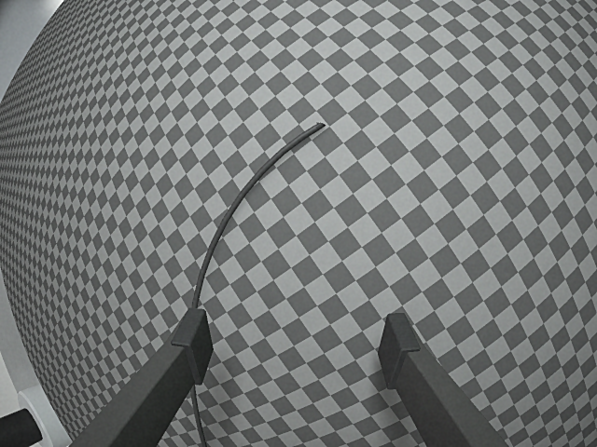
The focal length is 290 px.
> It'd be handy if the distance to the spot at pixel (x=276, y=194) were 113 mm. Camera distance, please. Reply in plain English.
The distance from the camera to the spot at pixel (x=276, y=194) is 131 mm.
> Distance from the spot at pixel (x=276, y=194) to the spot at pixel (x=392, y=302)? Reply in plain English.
Taking depth into account, the spot at pixel (x=392, y=302) and the spot at pixel (x=276, y=194) are 70 mm apart.
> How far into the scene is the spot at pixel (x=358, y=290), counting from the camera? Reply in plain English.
The range from the camera to the spot at pixel (x=358, y=290) is 120 mm.
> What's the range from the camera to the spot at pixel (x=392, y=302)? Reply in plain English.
The spot at pixel (x=392, y=302) has a depth from the camera of 116 mm.
